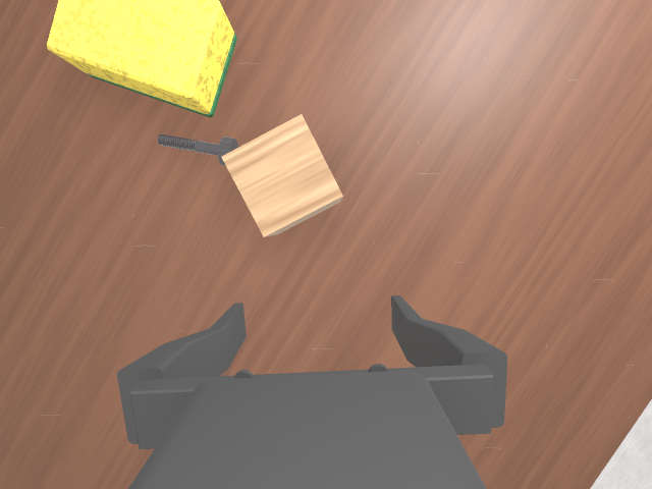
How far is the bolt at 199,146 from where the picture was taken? Roughly 8.4 inches.
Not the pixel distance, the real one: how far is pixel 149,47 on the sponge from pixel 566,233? Roughly 12.1 inches.
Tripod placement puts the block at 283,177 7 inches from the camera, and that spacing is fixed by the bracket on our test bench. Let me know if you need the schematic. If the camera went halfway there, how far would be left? 3.5 inches.
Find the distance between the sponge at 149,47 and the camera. Roughly 7.4 inches.
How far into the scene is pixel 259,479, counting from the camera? Roughly 1.9 inches.
